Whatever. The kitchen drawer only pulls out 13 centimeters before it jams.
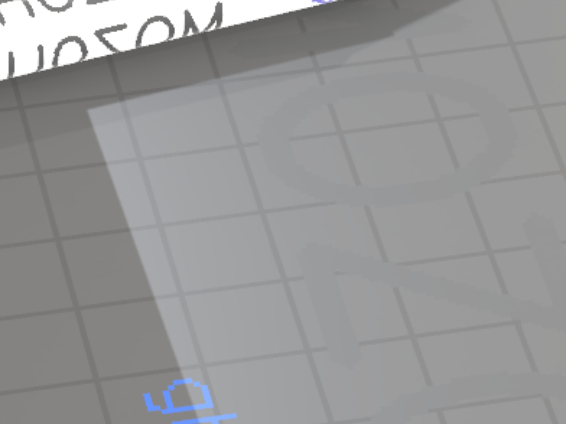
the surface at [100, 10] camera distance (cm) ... 46
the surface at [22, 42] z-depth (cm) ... 45
